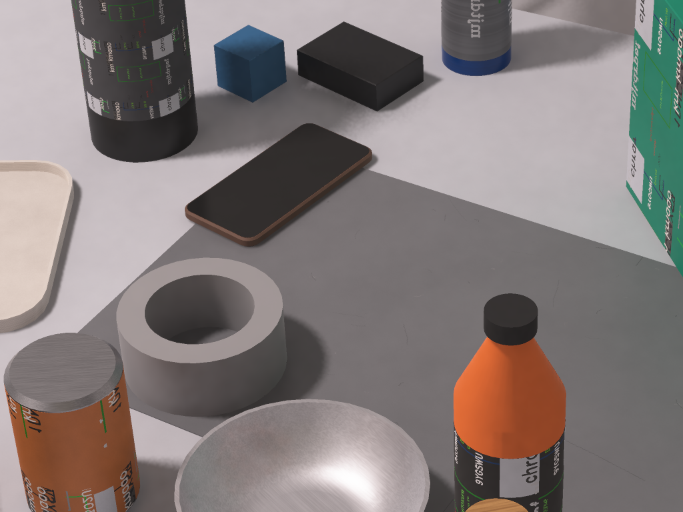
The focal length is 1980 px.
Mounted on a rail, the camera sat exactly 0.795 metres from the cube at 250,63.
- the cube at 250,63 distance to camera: 0.795 metres
